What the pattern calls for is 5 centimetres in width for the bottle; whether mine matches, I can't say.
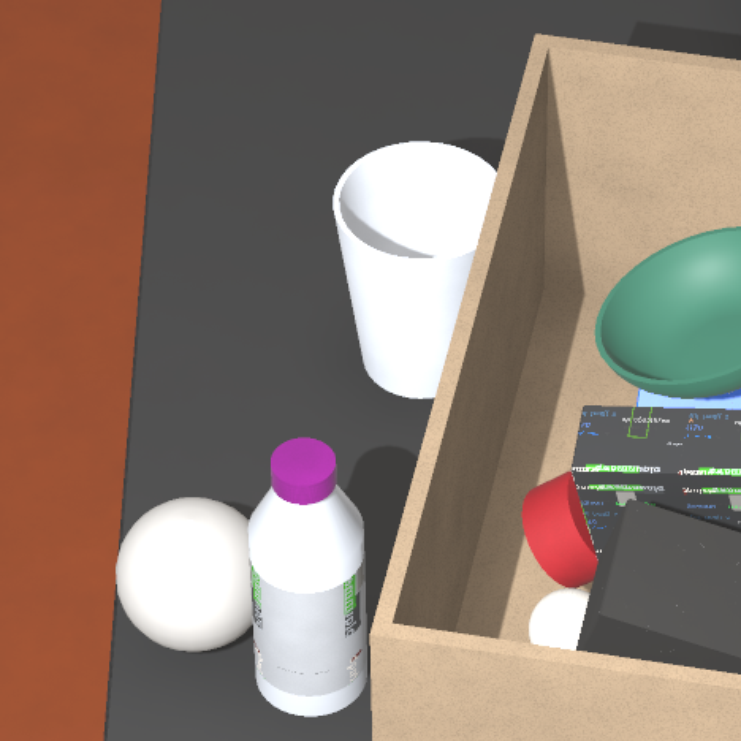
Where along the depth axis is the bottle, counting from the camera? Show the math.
True size ≈ 5.3 cm
Edges: (251, 579), (365, 575)
Size in pixels = √((365 − 251)² + (579 − 575)²) = 114 px
Focal length ≈ 4400 px
Distance = focal length × true size / size in pixels = 4400 × 5.3 / 114 = 204.6 cm
